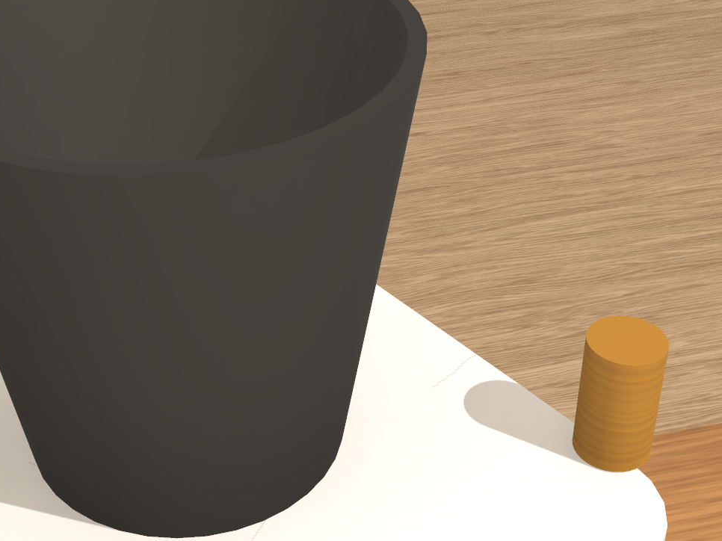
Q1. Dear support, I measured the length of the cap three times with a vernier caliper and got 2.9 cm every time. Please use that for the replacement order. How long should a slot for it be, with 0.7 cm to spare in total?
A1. 3.6 cm.

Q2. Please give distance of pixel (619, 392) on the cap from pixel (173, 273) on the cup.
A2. Approximately 9.1 cm.

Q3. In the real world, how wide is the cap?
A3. Approximately 1.4 cm.

